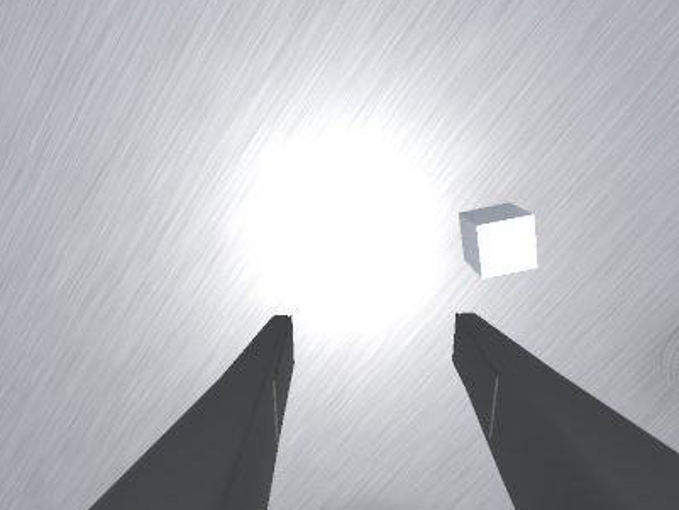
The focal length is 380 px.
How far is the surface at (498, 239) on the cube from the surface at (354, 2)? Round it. Around 0.16 m.
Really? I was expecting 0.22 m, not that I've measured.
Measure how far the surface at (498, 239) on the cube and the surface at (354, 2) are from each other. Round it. I'd say 0.16 m.
